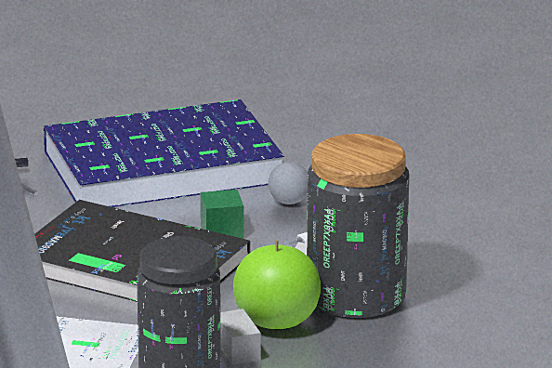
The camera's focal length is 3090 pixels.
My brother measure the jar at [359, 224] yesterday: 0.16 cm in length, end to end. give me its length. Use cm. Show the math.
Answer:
0.16 cm can't be right, so I'll go by the picture.
Distance ≈ 270.3 cm
Edge pixels: (355, 317), (359, 134)
Apparent size = √((359 - 355)² + (317 - 134)²) = 183 px
True size = distance · apparent size / focal length = 270.3 · 183 / 3090 = 16.0 cm
